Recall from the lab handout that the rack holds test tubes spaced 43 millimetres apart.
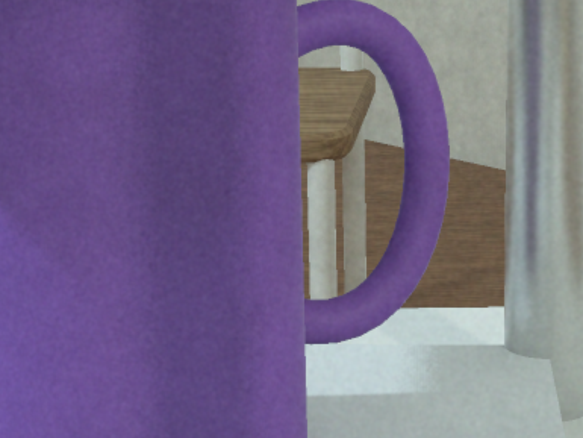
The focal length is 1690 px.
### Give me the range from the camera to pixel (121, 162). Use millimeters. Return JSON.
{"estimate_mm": 316}

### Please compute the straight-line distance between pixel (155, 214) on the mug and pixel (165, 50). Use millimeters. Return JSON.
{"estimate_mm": 31}

